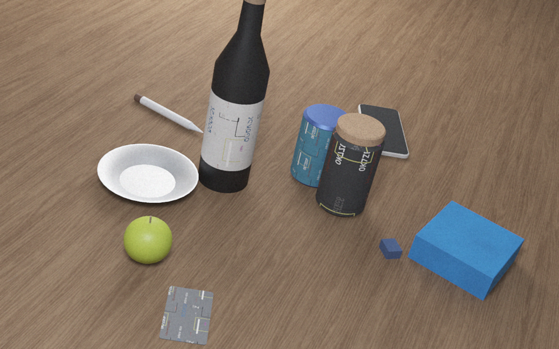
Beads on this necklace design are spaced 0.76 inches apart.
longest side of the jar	5.9 inches
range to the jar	40.9 inches
